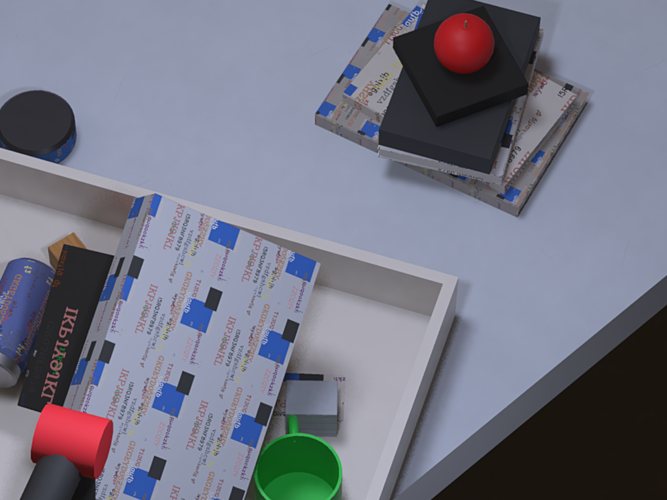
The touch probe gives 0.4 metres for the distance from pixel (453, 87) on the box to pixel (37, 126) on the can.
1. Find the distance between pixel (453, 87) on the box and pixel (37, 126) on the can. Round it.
Using the given value, 0.4 metres.
